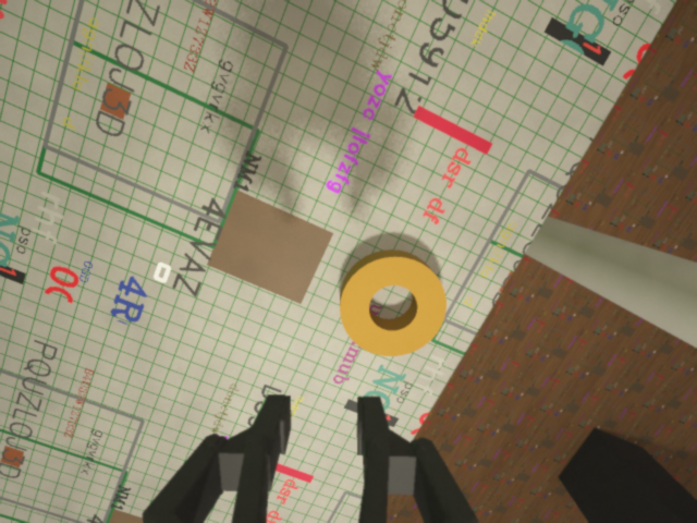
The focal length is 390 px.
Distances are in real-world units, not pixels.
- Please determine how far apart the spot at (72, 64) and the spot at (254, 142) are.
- 112 mm
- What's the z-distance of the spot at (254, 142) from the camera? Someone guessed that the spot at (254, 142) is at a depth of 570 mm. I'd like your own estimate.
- 244 mm
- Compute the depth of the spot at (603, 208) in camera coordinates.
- 1225 mm
